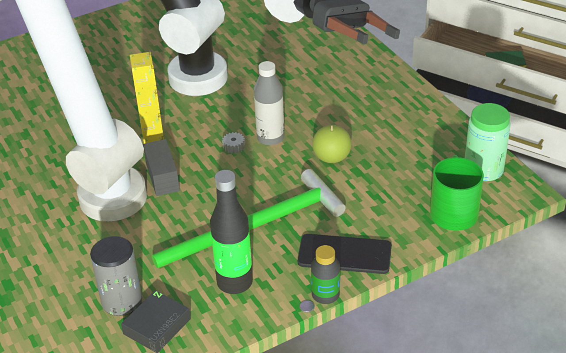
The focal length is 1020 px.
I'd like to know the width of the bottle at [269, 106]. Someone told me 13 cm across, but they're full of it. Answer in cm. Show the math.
Distance ≈ 188.9 cm
Edges: (255, 103), (282, 102)
Size in pixels = √((282 − 255)² + (103 − 102)²) = 27 px
Real size = distance × size in pixels / focal length = 188.9 × 27 / 1020 = 5.0 cm
